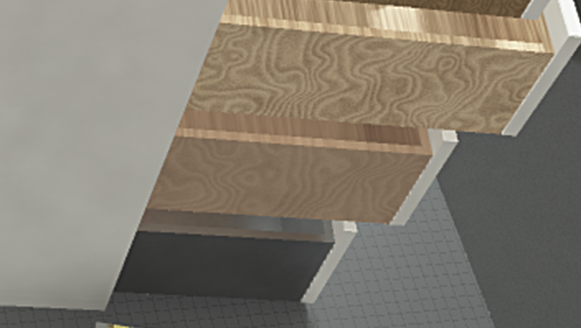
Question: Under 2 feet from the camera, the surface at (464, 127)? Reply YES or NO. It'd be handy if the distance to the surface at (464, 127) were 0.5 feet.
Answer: NO.

